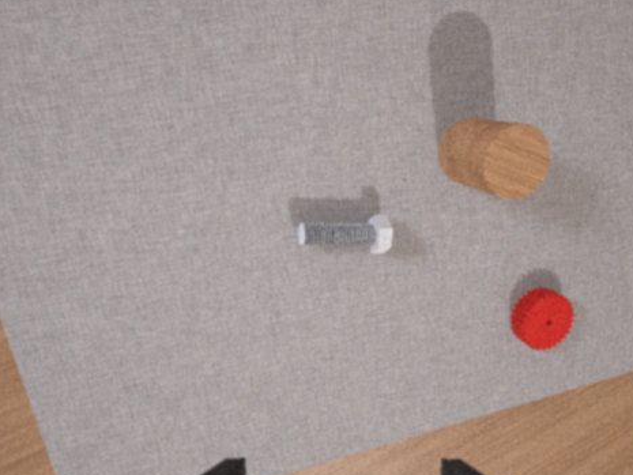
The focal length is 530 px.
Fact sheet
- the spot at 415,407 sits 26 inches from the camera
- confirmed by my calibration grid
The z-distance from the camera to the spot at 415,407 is 26 inches.
